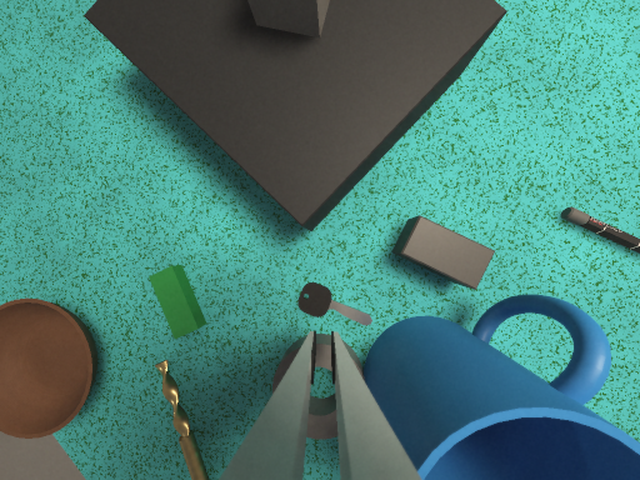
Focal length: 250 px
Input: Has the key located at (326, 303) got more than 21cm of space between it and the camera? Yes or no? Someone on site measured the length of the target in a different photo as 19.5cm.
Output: No
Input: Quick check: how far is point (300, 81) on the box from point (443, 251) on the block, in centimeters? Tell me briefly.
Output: Somewhere around 12.9cm.
